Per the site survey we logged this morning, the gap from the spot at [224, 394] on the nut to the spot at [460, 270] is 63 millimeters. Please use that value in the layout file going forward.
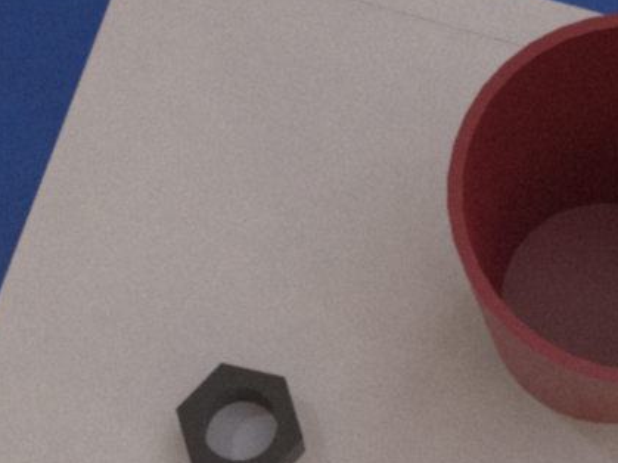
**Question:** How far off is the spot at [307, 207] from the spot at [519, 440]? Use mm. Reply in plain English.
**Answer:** Taking depth into account, the spot at [519, 440] and the spot at [307, 207] are 74 millimeters apart.

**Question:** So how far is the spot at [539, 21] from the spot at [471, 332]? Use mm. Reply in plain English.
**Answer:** A string stretched from the spot at [539, 21] to the spot at [471, 332] would measure 80 millimeters.

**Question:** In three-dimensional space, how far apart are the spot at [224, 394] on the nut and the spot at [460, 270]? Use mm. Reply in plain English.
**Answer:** Between the spot at [224, 394] on the nut and the spot at [460, 270], the distance is 63 millimeters.

